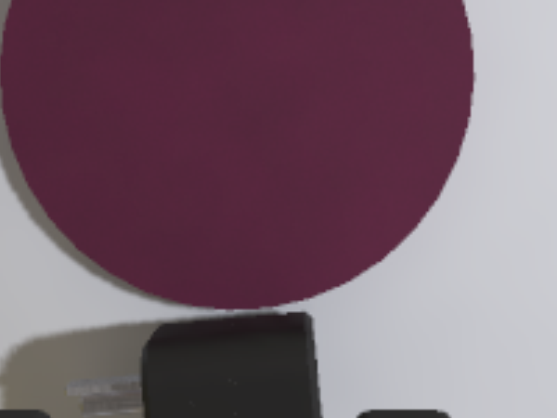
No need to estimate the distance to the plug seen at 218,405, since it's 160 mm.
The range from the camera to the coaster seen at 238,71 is 178 mm.
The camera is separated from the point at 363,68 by 178 mm.
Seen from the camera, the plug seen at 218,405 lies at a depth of 160 mm.
